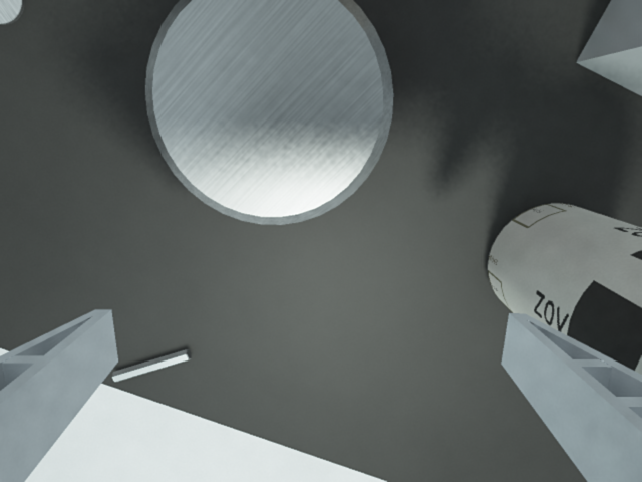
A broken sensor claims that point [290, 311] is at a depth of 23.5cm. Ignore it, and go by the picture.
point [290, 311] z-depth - 19.6cm
